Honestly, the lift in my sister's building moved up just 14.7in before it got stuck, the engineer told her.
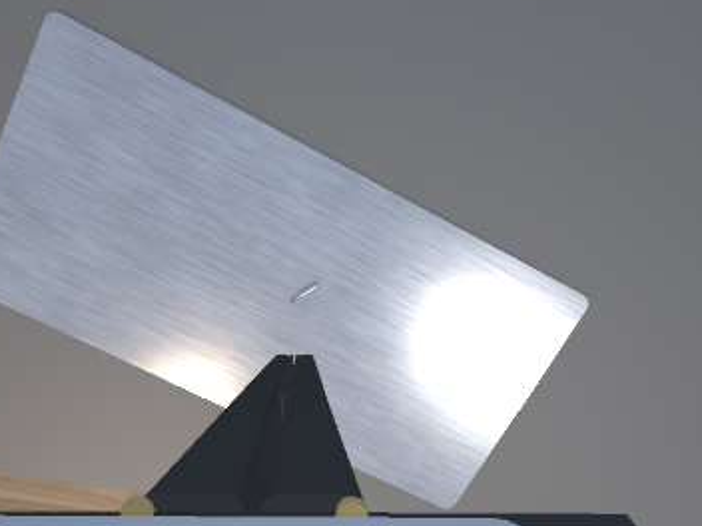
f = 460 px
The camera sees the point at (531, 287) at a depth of 18.7in.
